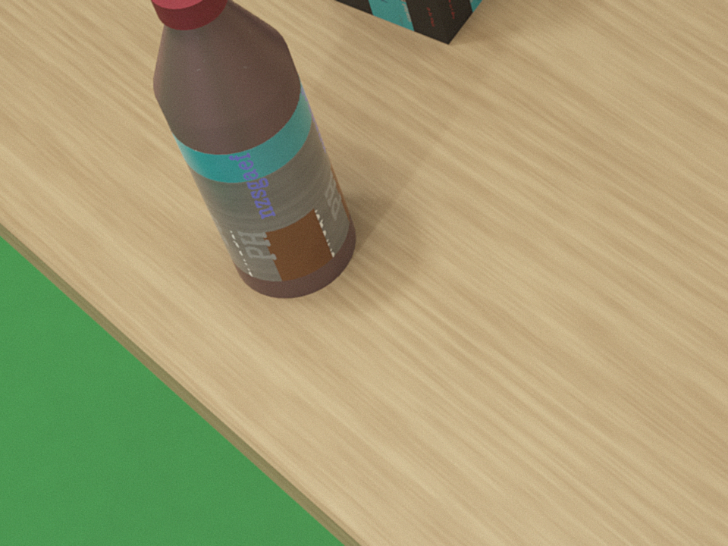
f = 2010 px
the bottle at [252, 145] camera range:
84 cm
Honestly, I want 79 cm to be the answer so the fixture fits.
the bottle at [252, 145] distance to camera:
84 cm
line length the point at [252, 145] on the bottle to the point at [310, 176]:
5 cm
